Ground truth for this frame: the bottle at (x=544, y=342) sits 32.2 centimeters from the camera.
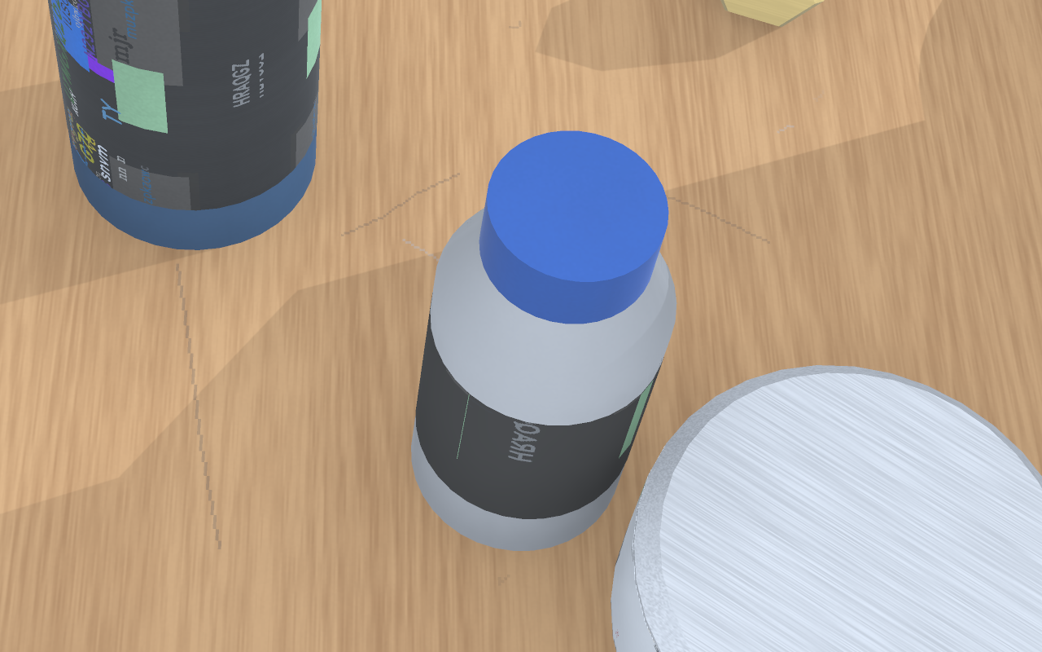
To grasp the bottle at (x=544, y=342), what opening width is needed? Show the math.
Distance = 32.2 cm (as stated)
Opposite edges: (430, 302), (656, 377)
Size in pixels = √((656 − 430)² + (377 − 302)²) = 238 px
Focal length ≈ 1850 px
Real size = distance × size in pixels ÷ focal length = 32.2 × 238 ÷ 1850 = 4.1 cm
